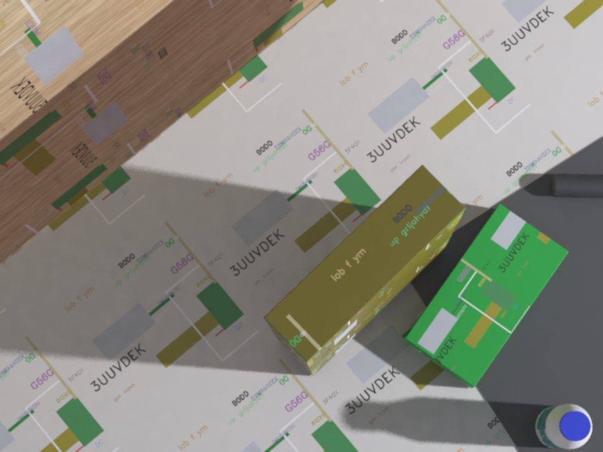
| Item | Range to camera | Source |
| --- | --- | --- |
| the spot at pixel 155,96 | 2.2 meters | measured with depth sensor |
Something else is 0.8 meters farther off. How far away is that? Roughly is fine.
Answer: 3 meters.
